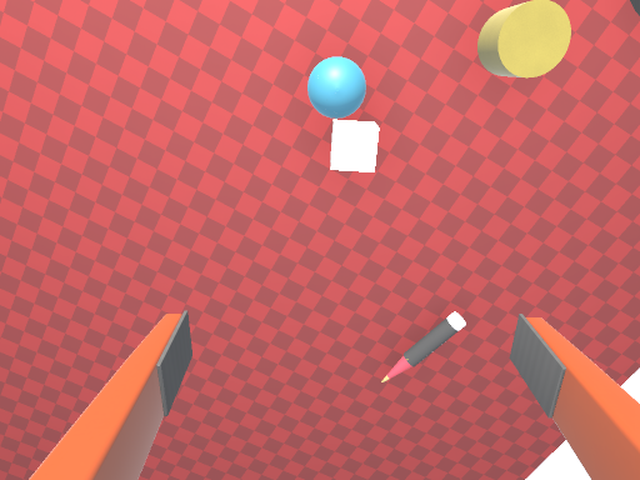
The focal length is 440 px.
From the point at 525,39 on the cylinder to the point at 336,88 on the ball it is 12.8 centimetres.
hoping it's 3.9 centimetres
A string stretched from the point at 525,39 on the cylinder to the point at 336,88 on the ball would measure 12.8 centimetres.
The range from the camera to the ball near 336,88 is 30.3 centimetres.
